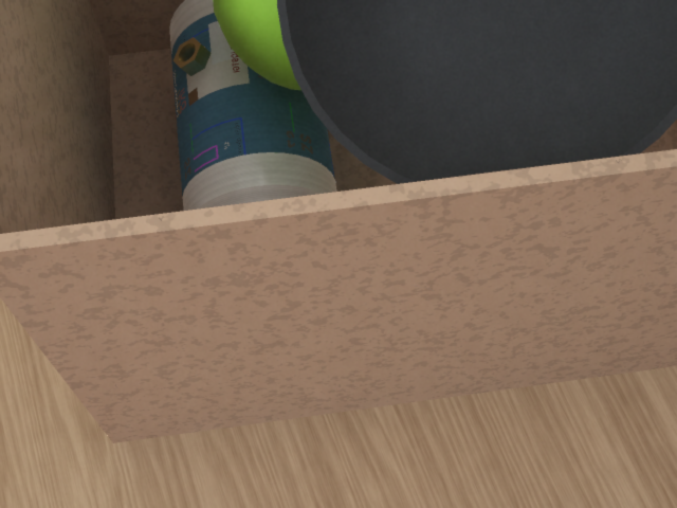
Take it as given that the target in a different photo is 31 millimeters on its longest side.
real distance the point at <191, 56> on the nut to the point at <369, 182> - 101 millimeters
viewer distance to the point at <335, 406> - 397 millimeters
